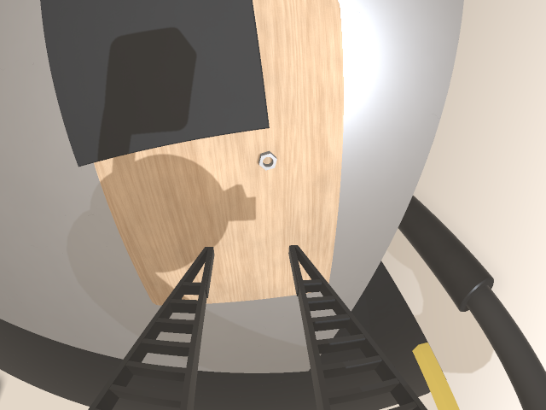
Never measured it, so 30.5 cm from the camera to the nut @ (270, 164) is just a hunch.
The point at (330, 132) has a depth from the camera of 20.4 cm.
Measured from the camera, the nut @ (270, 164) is 20.7 cm away.
